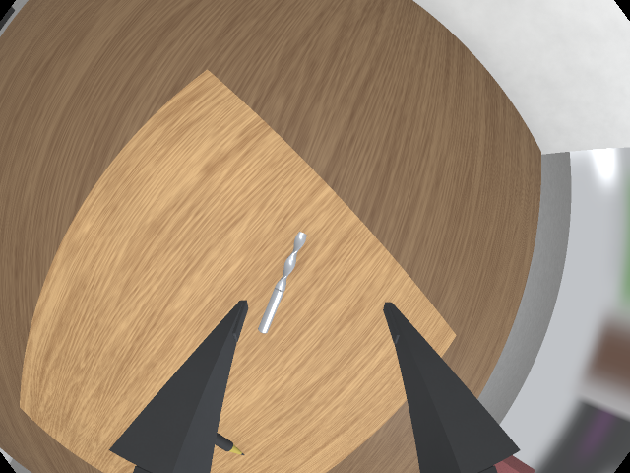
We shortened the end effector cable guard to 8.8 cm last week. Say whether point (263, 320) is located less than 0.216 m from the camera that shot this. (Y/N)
Y
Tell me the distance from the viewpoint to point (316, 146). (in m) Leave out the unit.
0.182
